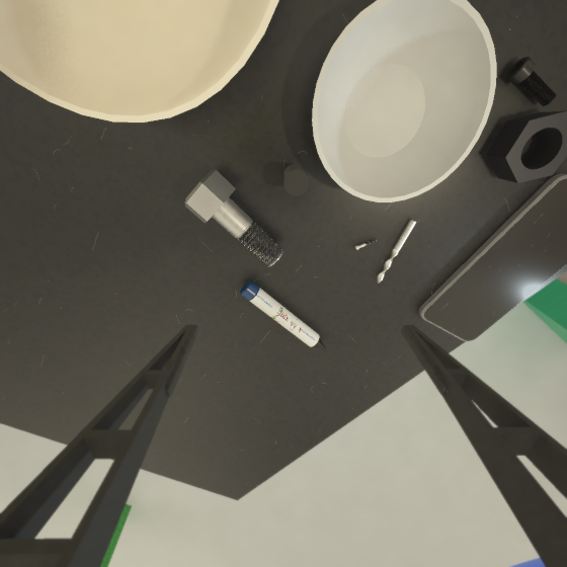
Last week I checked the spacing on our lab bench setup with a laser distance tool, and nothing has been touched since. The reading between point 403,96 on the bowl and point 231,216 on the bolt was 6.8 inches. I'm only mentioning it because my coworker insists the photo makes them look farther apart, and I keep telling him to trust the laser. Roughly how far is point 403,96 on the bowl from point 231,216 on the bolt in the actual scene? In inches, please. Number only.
6.8
